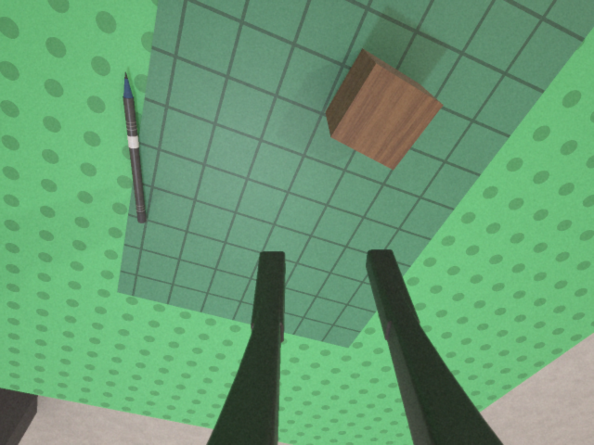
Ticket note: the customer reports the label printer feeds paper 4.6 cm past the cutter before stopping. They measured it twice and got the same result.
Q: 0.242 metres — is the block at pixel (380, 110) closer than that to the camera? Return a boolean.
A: true
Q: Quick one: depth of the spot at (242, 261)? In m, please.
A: about 0.34 metres
